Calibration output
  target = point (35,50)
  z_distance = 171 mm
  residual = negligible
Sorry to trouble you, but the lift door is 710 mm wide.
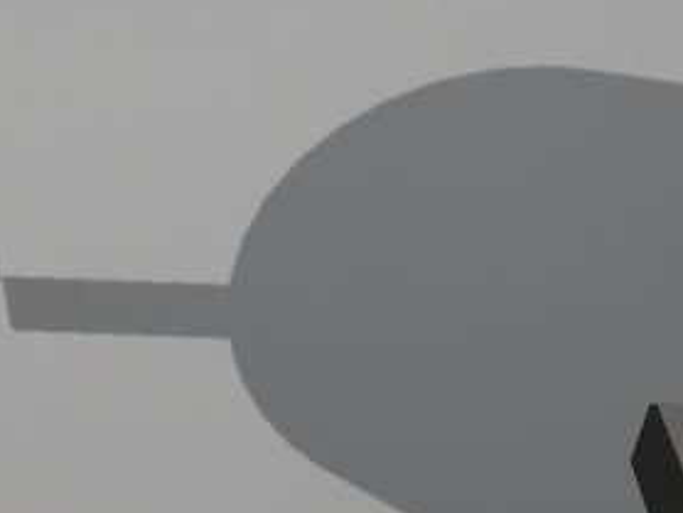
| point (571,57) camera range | 172 mm |
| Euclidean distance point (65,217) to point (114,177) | 15 mm |
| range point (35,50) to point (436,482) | 142 mm |
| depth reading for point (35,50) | 171 mm |
